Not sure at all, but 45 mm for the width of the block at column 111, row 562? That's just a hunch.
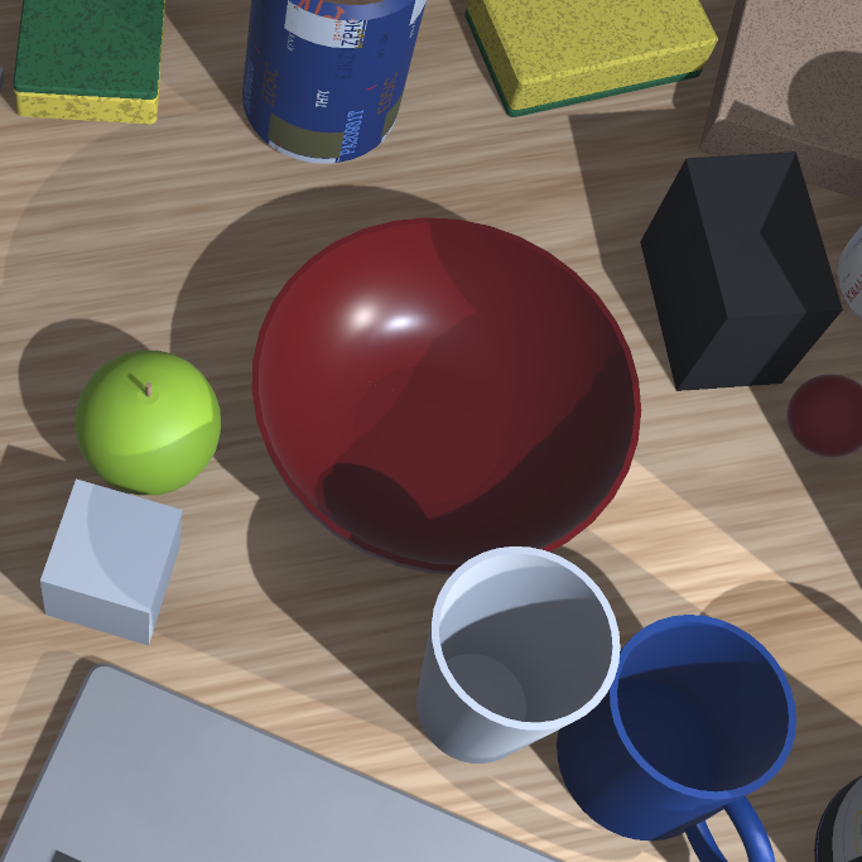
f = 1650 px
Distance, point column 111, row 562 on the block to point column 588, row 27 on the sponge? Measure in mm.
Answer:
I'd say 391 mm.
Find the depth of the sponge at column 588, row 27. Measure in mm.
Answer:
Its depth is about 872 mm.
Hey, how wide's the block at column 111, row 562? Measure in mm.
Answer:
About 53 mm.
